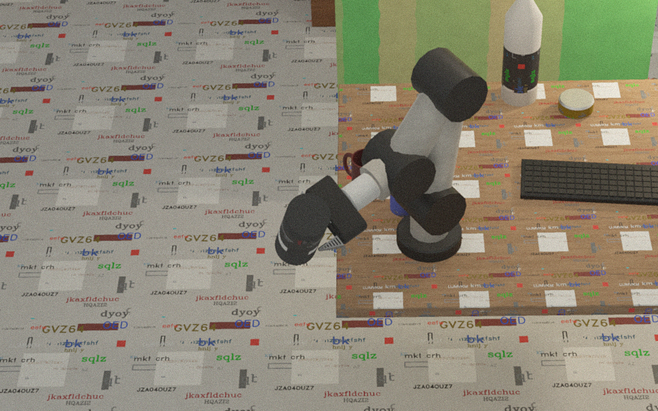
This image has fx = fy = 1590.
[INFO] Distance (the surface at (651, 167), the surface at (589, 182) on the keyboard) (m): 0.15
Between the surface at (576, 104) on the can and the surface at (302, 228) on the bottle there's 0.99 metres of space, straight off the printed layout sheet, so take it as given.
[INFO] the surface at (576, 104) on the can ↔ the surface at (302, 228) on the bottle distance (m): 0.99
